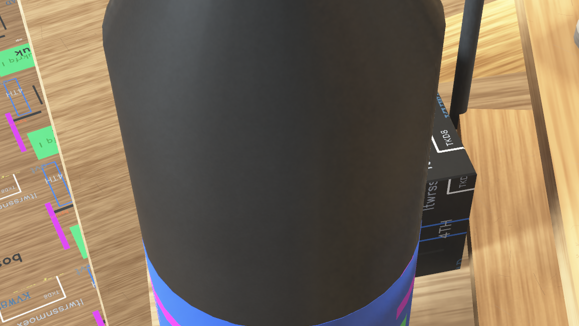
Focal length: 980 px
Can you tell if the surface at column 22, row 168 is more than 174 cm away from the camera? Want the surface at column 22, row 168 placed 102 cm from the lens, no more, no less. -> No
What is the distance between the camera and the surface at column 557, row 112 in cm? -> 32 cm
